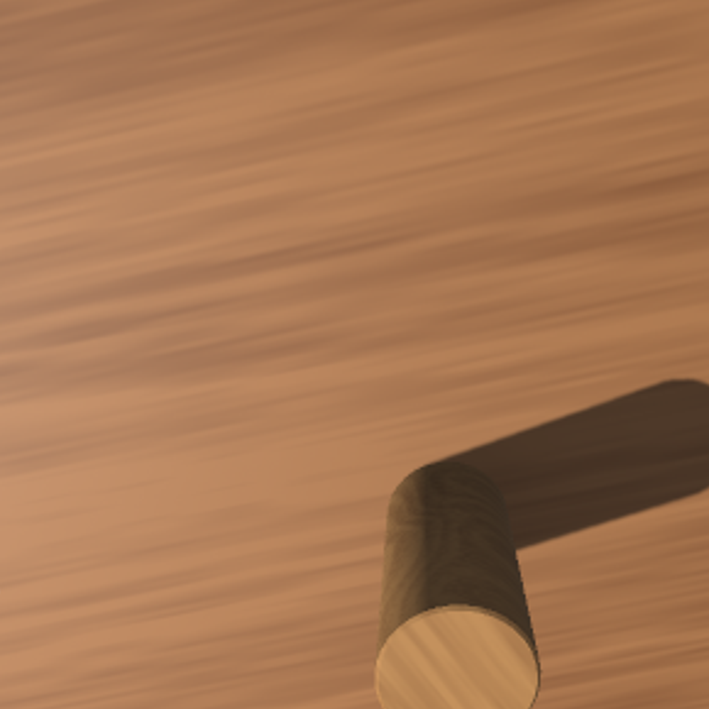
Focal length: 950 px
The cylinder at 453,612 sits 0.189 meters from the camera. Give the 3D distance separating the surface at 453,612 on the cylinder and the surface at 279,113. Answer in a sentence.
I get 0.133 meters.

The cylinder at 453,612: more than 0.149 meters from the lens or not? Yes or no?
yes

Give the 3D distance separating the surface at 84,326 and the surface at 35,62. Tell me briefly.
Straight line: 0.066 meters.

